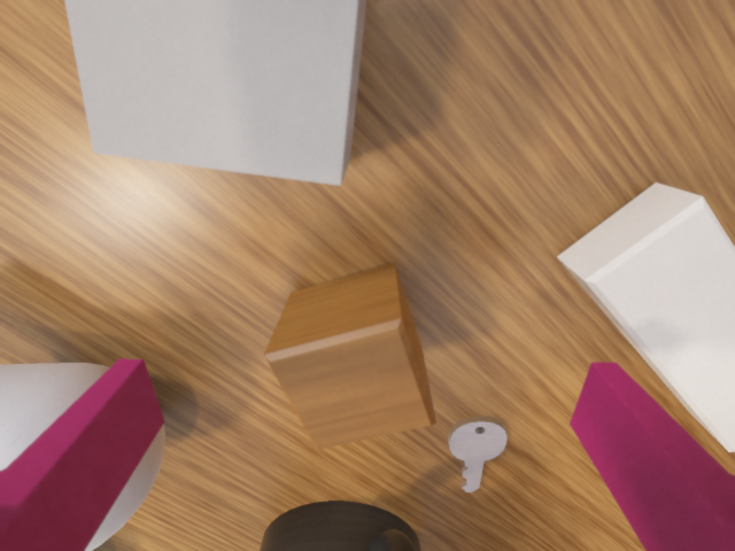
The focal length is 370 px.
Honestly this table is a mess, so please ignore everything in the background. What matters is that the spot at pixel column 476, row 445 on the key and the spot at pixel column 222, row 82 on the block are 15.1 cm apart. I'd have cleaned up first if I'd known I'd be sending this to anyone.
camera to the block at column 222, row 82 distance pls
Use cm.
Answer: 6.7 cm
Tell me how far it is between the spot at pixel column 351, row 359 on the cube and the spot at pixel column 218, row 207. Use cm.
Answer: 6.2 cm
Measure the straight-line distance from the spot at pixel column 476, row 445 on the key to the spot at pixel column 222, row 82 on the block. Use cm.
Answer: 15.1 cm
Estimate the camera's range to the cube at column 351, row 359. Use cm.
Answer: 9.1 cm
